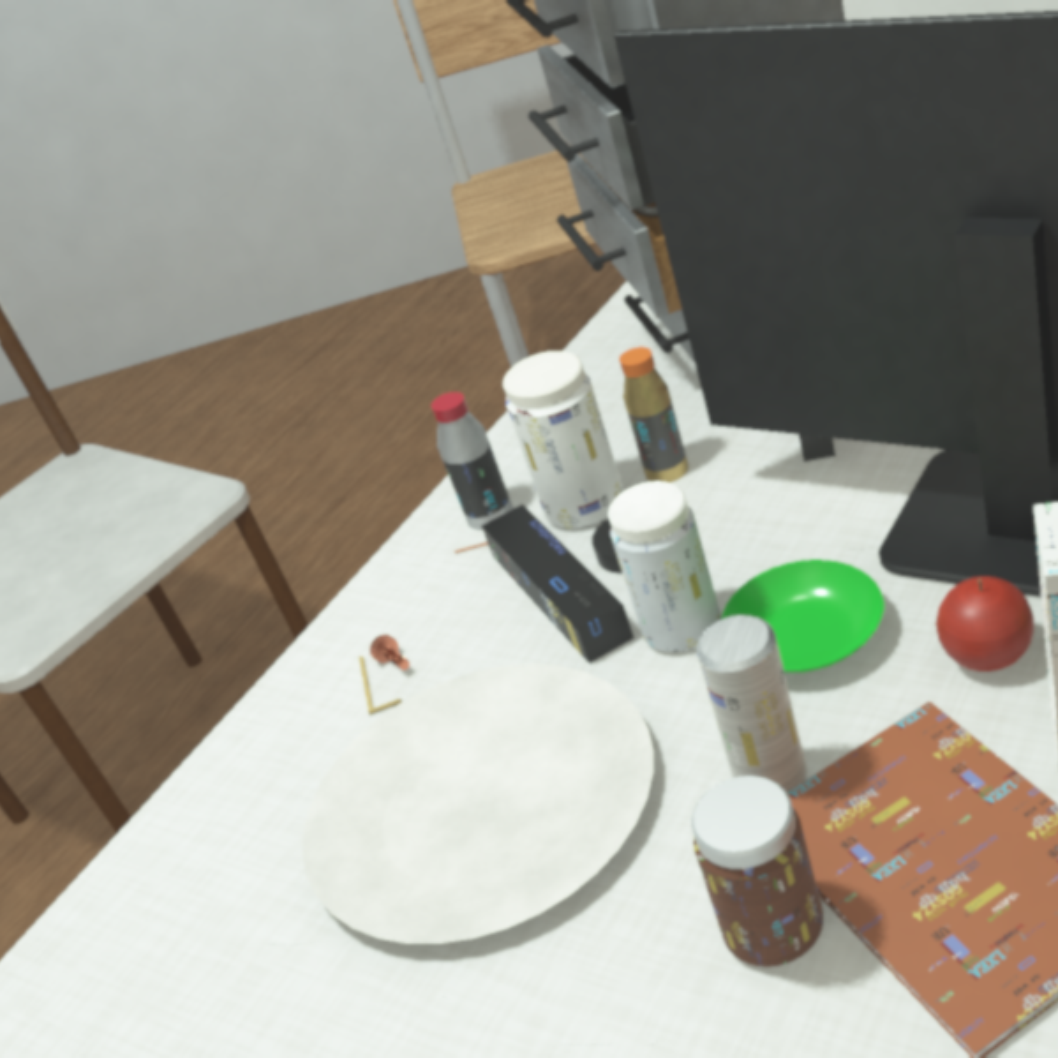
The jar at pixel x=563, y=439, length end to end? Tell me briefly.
The true length of the jar at pixel x=563, y=439, not its pixel size, is 159mm.
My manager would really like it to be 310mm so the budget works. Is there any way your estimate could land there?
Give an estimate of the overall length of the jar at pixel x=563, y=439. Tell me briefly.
The true length of the jar at pixel x=563, y=439, not its pixel size, is 159mm.
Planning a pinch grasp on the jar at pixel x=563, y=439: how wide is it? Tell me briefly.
The width across the jar at pixel x=563, y=439 works out to 74mm.
